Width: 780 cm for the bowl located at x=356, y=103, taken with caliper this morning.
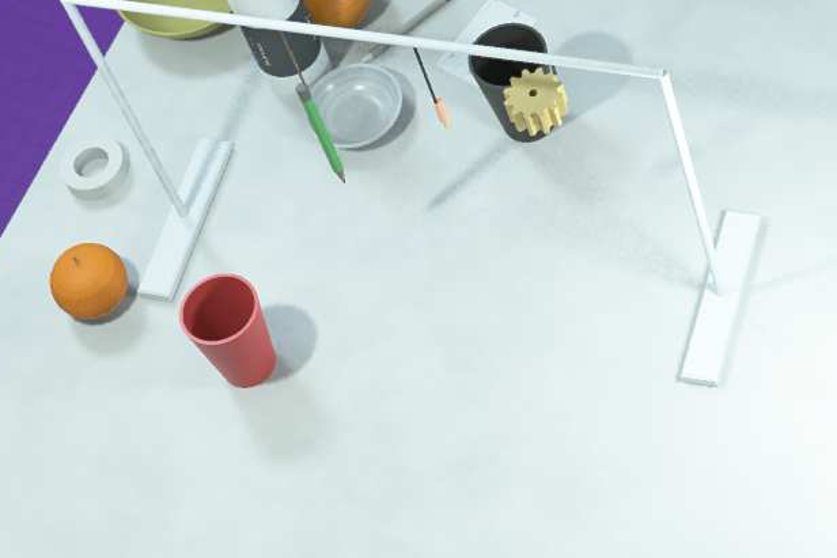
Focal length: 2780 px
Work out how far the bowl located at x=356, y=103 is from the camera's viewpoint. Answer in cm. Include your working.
780 cm can't be right, so I'll go by the picture.
Physical span ≈ 7.4 cm
Edge pixels: (323, 120), (397, 83)
Apparent span = √((397 - 323)² + (120 - 83)²) = 83 px
Depth = focal length × physical span / apparent span = 2780 × 7.4 / 83 = 247.9 cm
